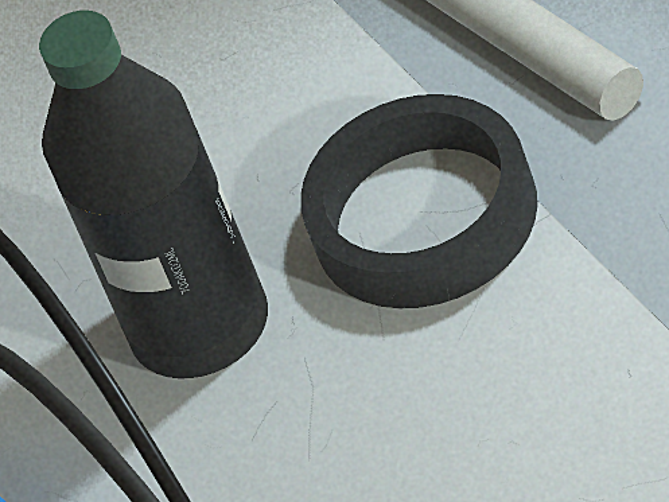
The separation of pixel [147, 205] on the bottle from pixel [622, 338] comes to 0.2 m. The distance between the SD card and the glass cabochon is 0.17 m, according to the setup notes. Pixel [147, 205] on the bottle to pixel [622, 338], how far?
0.2 m
